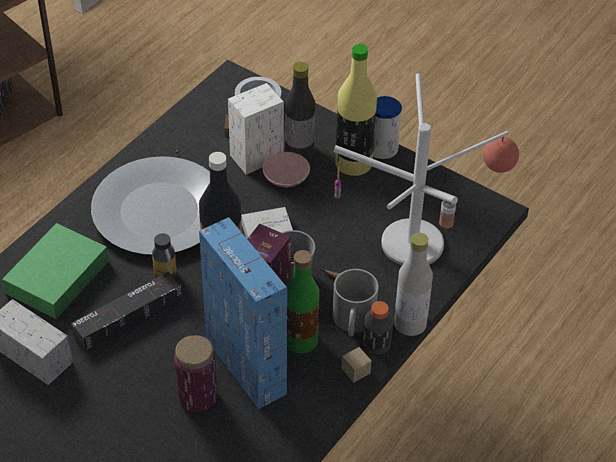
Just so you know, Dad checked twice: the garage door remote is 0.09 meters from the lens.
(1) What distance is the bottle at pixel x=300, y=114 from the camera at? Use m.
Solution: 2.68 meters
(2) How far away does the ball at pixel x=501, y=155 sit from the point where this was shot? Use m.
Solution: 2.49 meters
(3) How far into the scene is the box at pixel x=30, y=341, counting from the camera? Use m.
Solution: 2.36 meters
